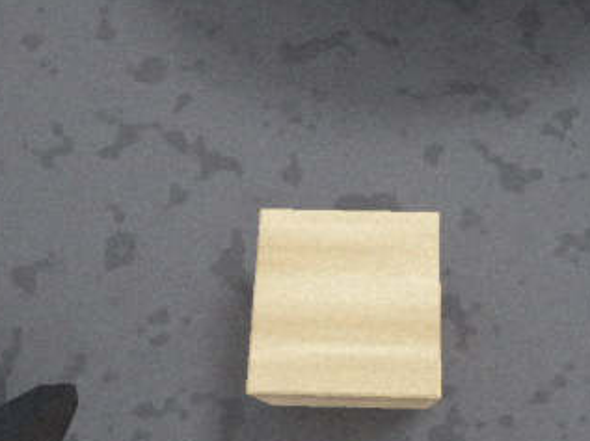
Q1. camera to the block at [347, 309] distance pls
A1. Approx. 132 mm.

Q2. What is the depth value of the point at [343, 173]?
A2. Approx. 178 mm.

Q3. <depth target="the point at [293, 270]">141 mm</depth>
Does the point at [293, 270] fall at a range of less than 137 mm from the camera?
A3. No.

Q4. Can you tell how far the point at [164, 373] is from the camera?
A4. Approx. 174 mm.

